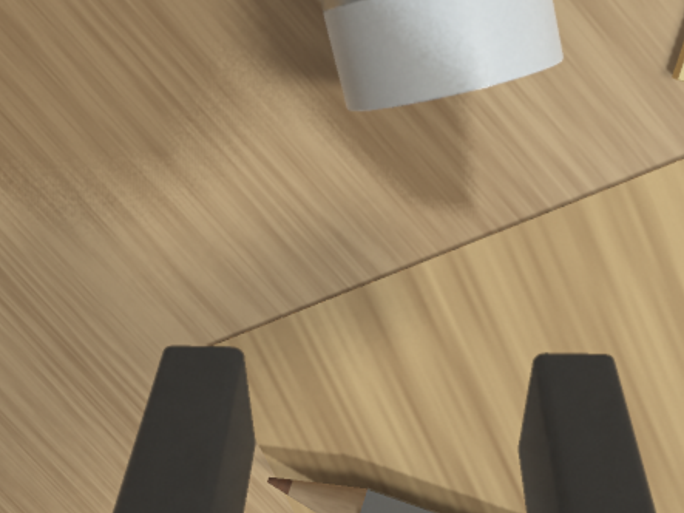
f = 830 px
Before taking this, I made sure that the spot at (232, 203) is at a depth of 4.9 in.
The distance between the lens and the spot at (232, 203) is 4.9 in.
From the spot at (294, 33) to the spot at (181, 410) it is 2.3 in.
